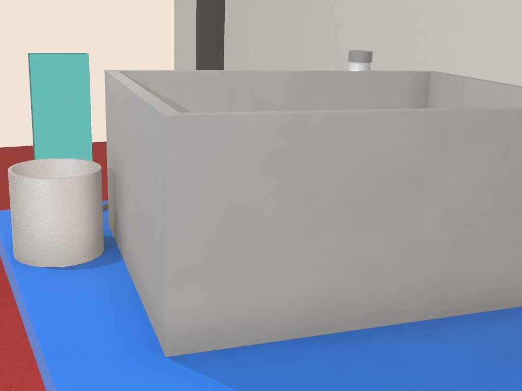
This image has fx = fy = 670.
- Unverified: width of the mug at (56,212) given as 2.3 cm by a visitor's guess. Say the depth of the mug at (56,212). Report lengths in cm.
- 60.4 cm
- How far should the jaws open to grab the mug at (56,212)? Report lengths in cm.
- 8.2 cm
